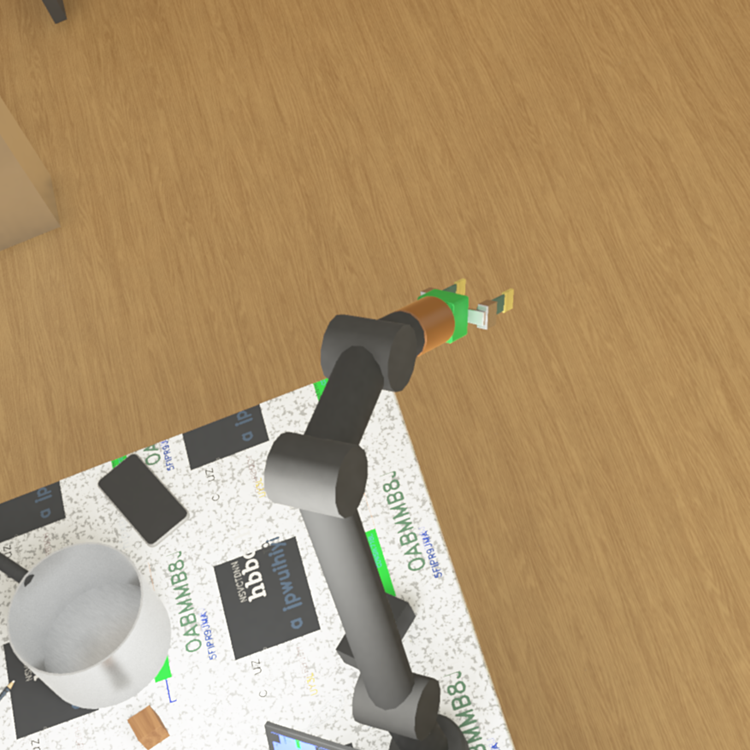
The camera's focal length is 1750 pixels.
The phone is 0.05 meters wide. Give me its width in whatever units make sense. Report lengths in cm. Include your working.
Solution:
Real size ≈ 5.0 cm (as stated)
There's nothing to calculate: the width is 5.0 cm.
